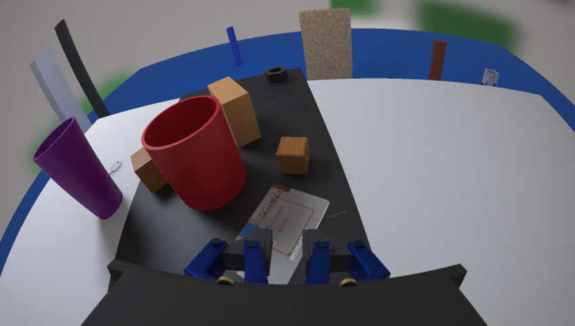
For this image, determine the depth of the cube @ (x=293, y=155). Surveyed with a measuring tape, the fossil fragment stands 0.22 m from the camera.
Depth: 0.192 m.

